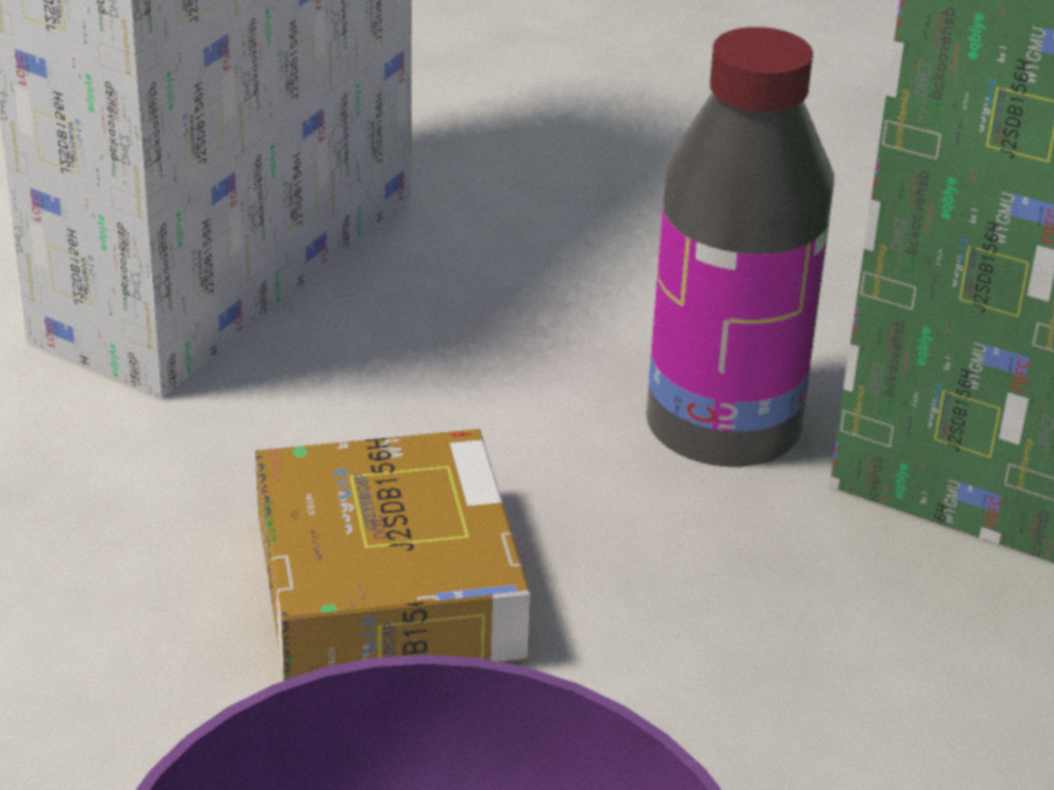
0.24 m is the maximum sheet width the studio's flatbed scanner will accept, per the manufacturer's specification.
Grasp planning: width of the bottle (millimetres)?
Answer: 51 mm.
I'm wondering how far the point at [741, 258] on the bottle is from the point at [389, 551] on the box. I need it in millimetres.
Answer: 141 mm.
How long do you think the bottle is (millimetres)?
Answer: 146 mm.
